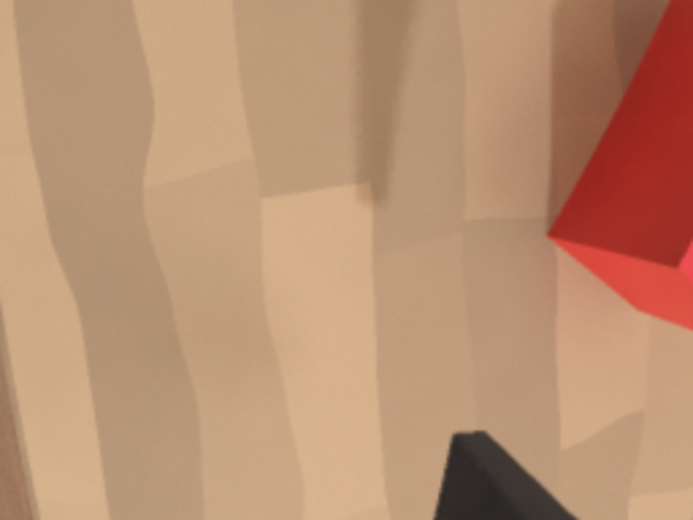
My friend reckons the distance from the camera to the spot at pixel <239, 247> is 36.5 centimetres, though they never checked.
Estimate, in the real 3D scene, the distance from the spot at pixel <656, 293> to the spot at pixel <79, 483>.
approximately 11.5 centimetres
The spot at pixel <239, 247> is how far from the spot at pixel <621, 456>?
approximately 10 centimetres
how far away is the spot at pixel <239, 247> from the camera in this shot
approximately 13.9 centimetres
